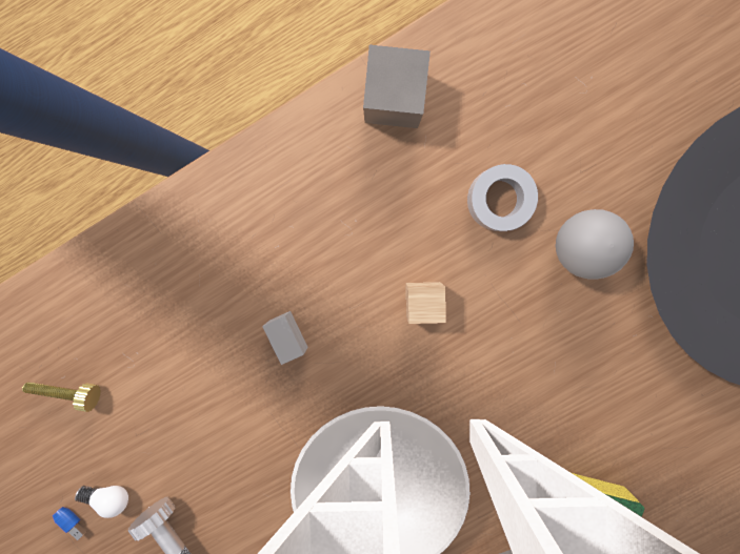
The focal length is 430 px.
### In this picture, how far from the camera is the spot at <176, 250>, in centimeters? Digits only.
38.8

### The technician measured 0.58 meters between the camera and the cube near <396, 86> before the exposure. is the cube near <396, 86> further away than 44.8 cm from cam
yep

